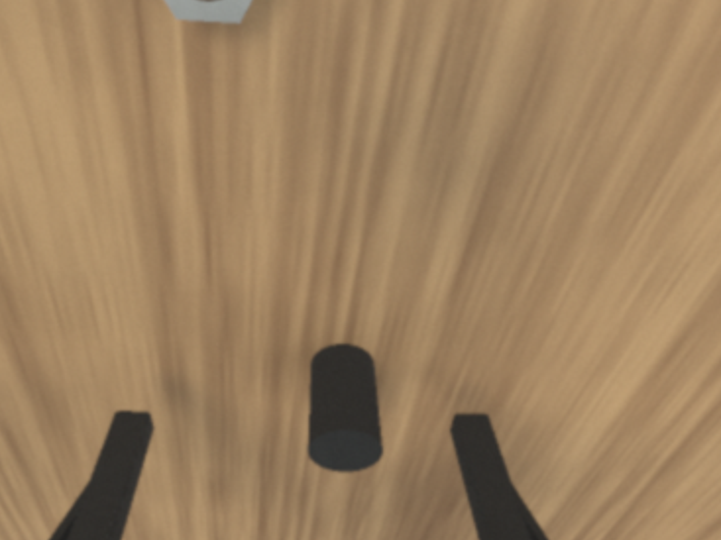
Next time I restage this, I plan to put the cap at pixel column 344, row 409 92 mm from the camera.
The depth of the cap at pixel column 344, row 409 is 112 mm.
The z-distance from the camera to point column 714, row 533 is 198 mm.
